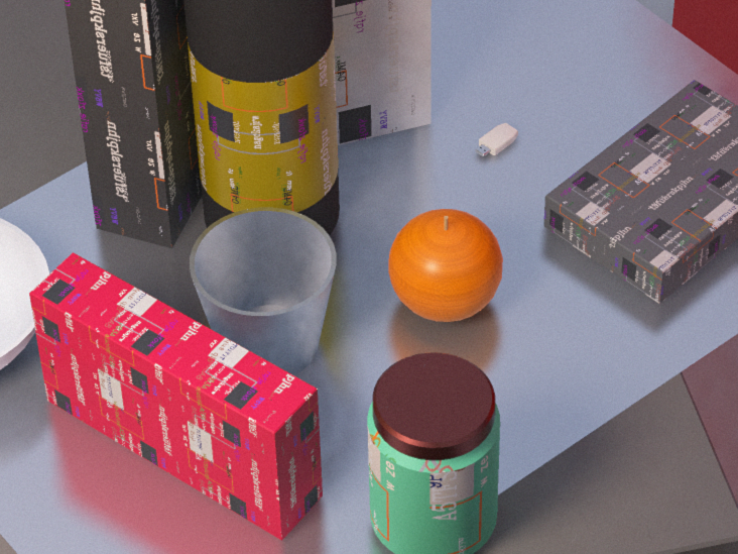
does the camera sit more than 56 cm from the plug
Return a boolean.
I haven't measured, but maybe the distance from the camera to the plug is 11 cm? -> True
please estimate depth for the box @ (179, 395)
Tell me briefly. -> Close to 140 cm.
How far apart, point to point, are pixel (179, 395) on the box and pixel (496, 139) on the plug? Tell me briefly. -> Close to 35 cm.
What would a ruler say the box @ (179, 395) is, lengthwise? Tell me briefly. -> Around 19 cm, longest side.
